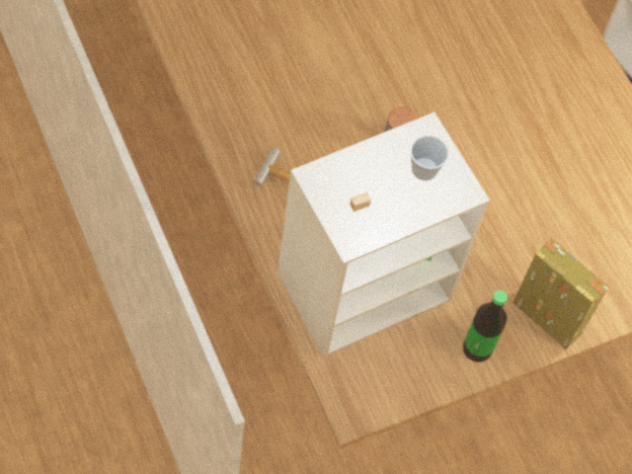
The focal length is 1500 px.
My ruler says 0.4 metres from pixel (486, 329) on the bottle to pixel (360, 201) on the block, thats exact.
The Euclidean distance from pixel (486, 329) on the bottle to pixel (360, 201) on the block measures 0.4 metres.
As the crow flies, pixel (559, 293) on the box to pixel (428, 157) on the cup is 0.4 metres.
